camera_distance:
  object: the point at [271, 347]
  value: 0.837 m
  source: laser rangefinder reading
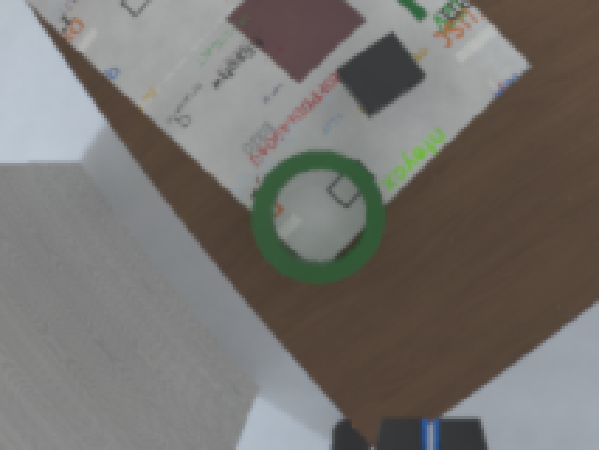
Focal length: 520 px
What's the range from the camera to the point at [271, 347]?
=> 0.837 m
